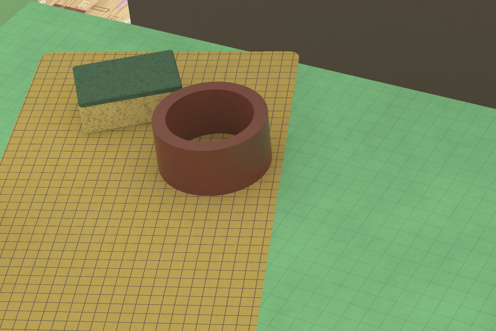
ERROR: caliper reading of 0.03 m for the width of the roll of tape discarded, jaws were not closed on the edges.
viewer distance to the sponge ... 1.33 m.
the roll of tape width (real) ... 0.1 m.
